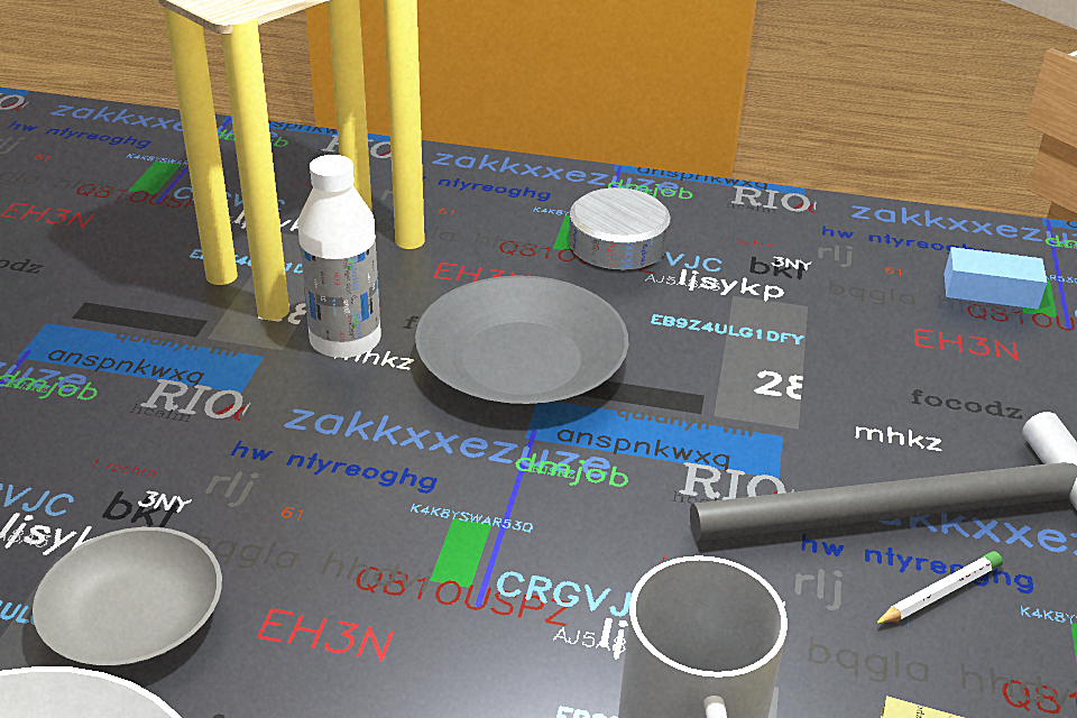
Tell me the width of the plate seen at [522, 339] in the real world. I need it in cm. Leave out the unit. 15.9
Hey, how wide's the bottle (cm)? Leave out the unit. 5.3
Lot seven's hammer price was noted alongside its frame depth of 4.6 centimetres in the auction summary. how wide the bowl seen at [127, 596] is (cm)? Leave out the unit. 10.7
